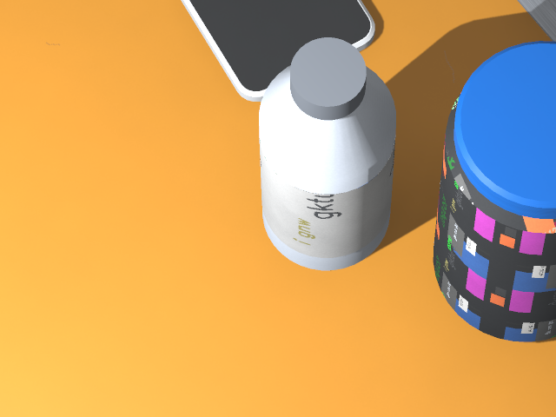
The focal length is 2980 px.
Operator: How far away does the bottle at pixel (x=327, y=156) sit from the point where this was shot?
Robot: Roughly 1.19m
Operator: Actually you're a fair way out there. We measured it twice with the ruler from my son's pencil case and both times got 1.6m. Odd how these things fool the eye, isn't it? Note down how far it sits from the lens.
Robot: 1.6m
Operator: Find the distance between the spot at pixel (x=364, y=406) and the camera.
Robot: Roughly 1.702m
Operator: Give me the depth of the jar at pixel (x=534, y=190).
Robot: Roughly 1.534m
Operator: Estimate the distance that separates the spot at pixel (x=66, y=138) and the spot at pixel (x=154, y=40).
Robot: Roughly 0.082m
